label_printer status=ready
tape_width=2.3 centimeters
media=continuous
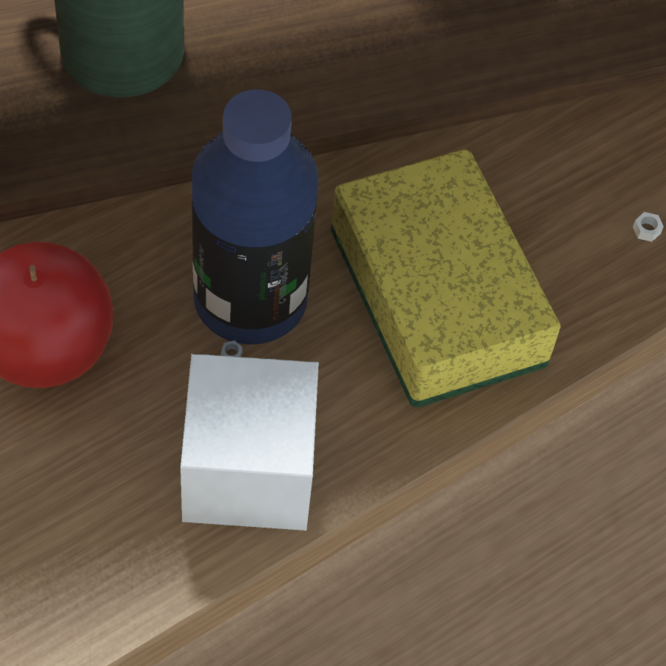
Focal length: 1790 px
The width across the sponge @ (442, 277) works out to 8.1 centimeters.
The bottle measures 5.7 centimeters across.
